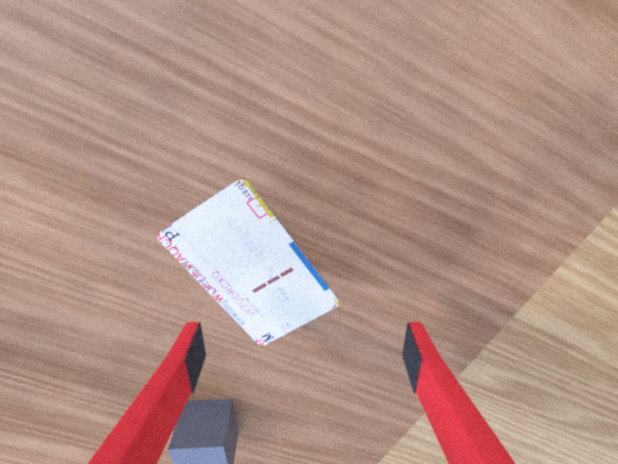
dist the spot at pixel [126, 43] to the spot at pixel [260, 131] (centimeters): 6
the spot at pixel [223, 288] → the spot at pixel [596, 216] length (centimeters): 19
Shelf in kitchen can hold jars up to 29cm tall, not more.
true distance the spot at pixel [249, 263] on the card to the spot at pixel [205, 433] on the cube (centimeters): 10.6
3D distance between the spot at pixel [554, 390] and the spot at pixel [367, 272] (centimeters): 15.8
